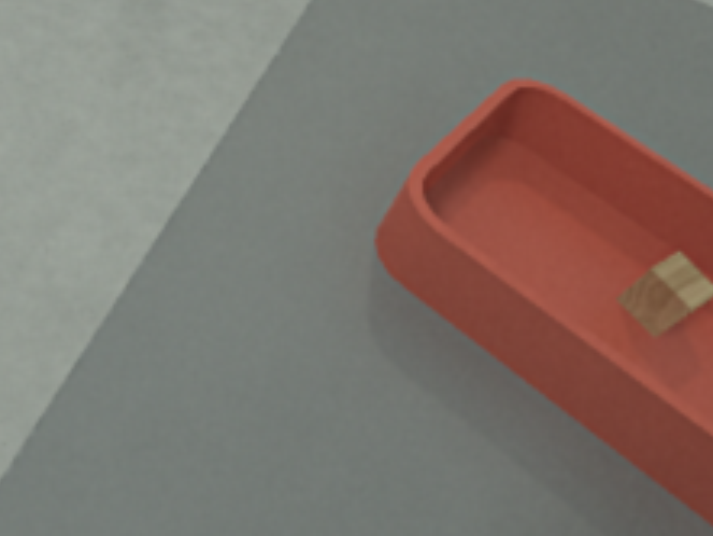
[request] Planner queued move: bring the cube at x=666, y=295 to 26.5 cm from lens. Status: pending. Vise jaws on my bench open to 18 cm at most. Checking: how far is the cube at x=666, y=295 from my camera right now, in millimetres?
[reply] 445mm.
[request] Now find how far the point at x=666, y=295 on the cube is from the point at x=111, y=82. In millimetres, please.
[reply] Roughly 1596mm in a straight line.
